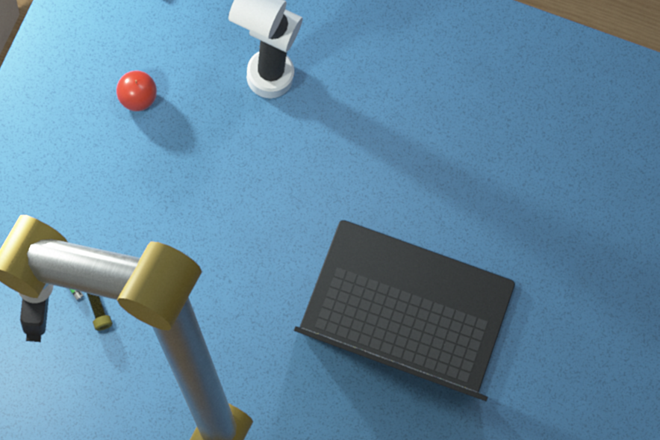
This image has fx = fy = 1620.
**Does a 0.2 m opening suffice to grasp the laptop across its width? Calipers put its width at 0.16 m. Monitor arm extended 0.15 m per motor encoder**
Yes.

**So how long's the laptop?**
0.23 m end to end.

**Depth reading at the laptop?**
The depth is 2.04 m.

